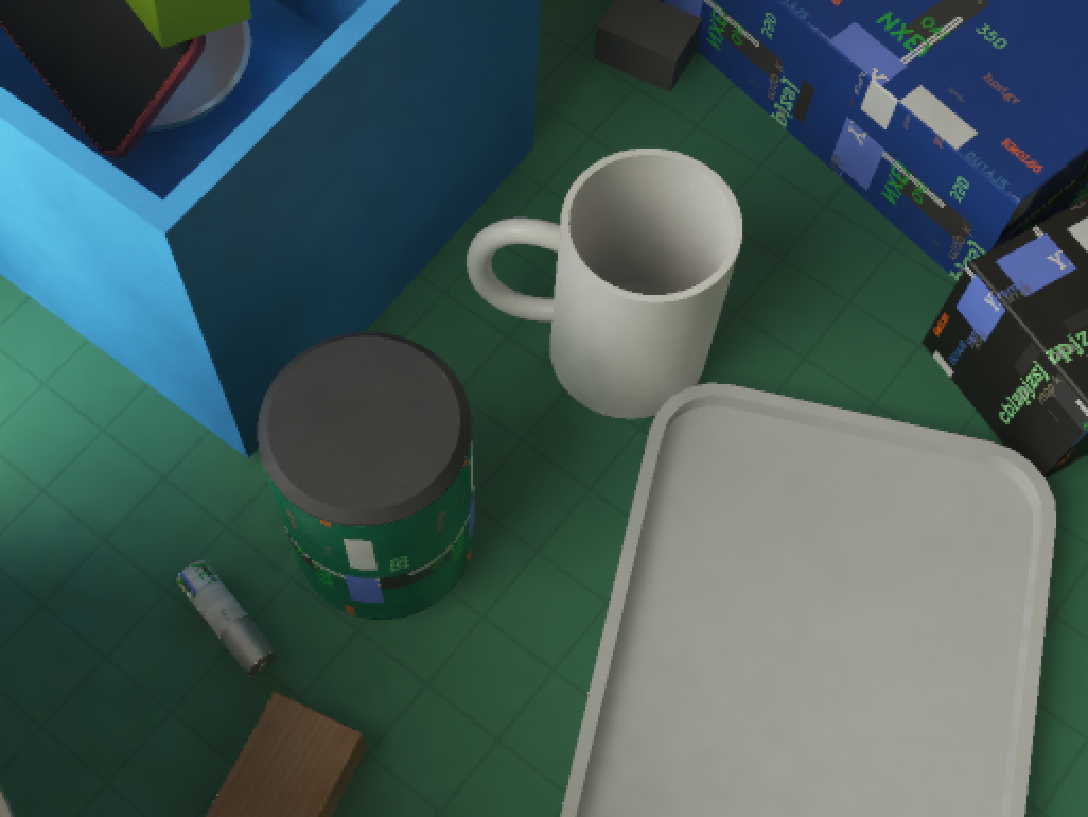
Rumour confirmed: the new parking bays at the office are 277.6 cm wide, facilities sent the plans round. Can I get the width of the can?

7 cm

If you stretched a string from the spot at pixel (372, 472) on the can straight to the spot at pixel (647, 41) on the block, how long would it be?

29.3 cm

